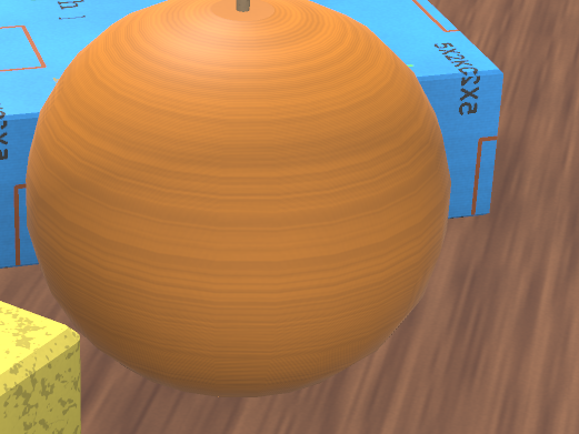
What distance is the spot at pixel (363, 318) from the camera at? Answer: 35.6 centimetres
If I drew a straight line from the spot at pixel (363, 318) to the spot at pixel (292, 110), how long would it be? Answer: 4.1 centimetres
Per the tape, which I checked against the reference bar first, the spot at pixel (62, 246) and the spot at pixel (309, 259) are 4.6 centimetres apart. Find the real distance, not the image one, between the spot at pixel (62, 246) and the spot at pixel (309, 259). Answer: 4.6 centimetres
